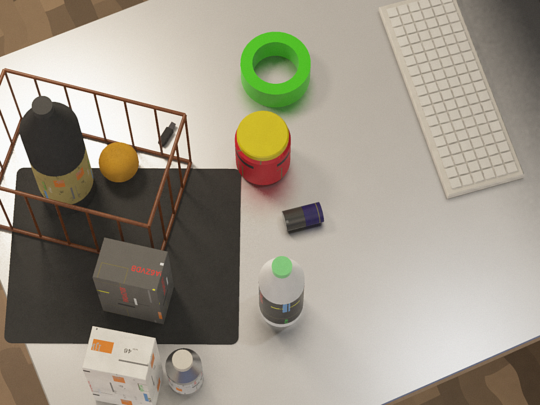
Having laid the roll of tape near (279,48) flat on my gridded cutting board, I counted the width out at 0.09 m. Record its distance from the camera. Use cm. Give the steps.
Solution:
Physical size: about 9.0 cm, as given
Endpoints: (240, 69), (310, 69)
Size in pixels = 310 - 240 = 70 px
Focal length: about 1530 px
Depth = focal length * physical size / size in pixels = 1530 * 9.0 / 70 = 196.7 cm
